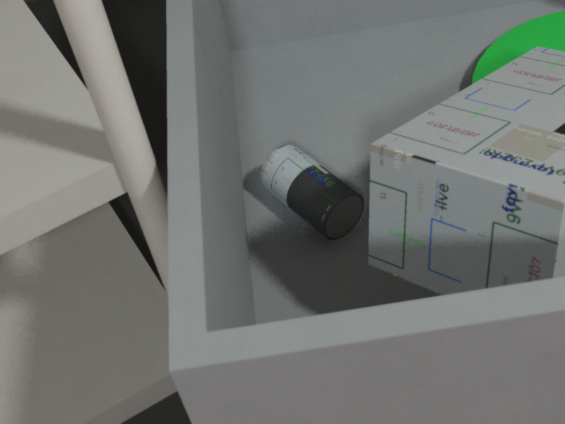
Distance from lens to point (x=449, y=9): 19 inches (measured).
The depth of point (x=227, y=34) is 18.9 inches.
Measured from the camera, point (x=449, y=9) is 19 inches away.
